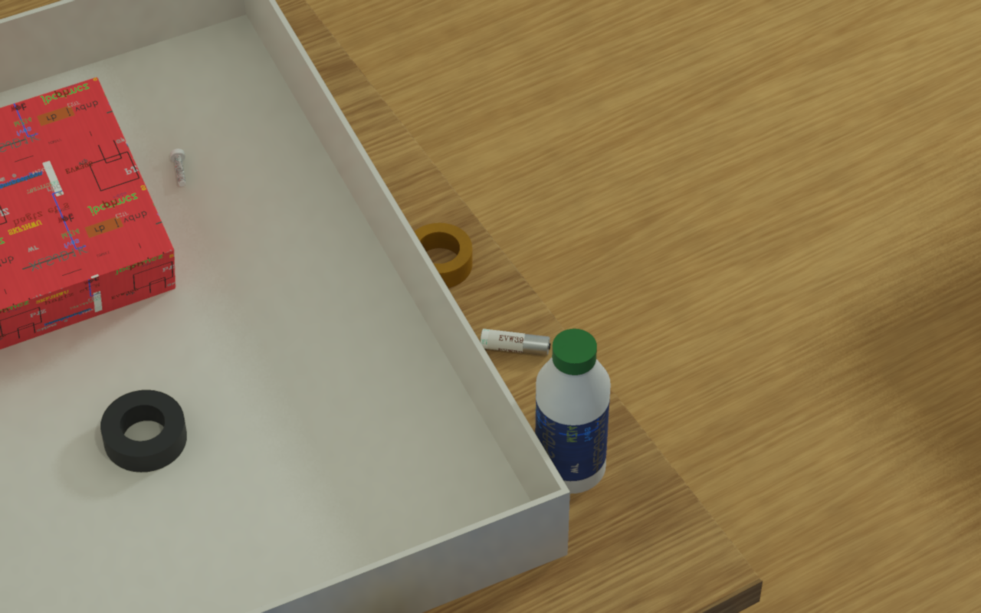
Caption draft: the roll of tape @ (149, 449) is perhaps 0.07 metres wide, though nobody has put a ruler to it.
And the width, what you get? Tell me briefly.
Width-wise, the roll of tape @ (149, 449) comes in at 0.06 metres.

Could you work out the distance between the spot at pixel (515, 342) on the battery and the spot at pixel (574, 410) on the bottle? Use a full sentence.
Between the spot at pixel (515, 342) on the battery and the spot at pixel (574, 410) on the bottle, the distance is 0.16 metres.

